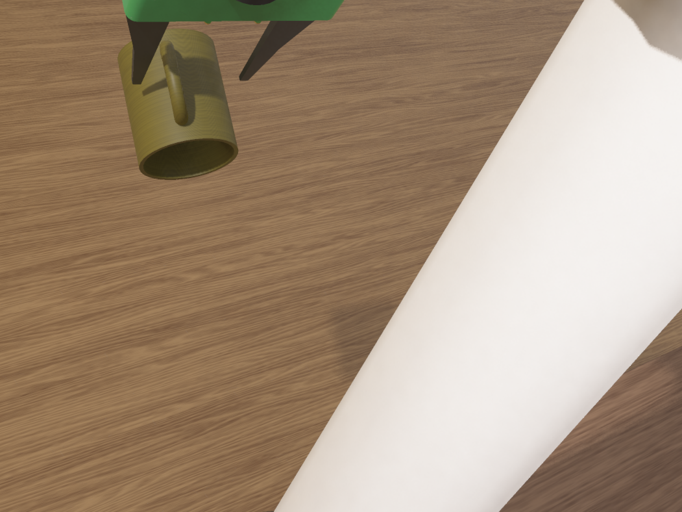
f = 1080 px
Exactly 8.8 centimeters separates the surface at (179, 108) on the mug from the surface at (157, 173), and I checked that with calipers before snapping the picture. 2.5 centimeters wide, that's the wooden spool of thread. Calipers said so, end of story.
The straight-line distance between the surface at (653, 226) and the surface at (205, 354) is 174.6 centimeters.
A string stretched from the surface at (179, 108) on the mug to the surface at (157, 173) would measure 8.8 centimeters.
